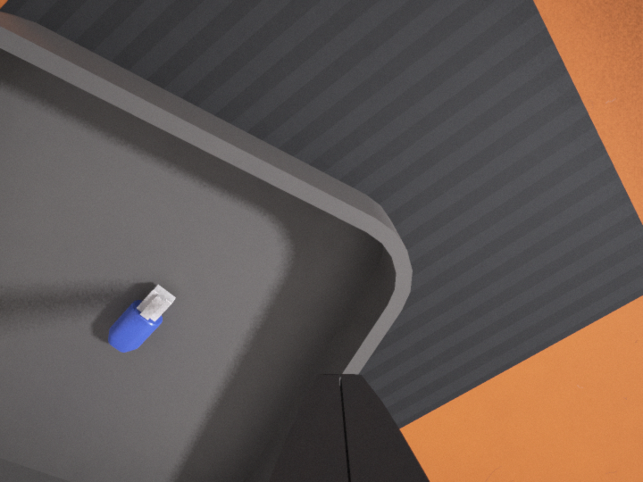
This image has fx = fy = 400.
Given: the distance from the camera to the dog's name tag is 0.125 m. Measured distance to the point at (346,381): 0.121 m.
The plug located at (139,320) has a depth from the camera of 0.184 m.
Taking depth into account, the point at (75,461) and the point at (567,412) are 0.281 m apart.
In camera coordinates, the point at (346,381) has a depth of 0.121 m.
